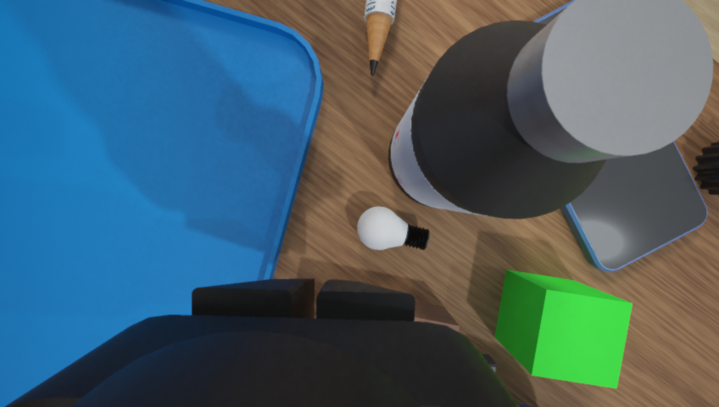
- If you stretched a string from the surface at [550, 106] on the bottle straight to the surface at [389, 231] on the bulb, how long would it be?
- Somewhere around 11.2cm.
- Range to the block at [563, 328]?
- It's 14.7cm away.
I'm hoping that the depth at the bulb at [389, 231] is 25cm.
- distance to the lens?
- The camera is 16.3cm from the bulb at [389, 231].
